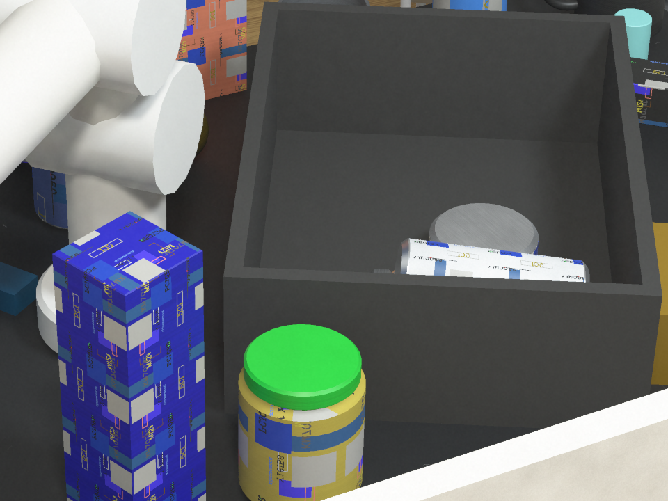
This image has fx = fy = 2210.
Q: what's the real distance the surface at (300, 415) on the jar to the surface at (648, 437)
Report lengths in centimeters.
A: 39.4
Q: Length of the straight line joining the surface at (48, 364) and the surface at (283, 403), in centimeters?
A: 26.1
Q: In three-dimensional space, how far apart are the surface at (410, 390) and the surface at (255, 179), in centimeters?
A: 19.8
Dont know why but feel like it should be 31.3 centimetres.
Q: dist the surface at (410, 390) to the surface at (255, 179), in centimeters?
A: 19.8
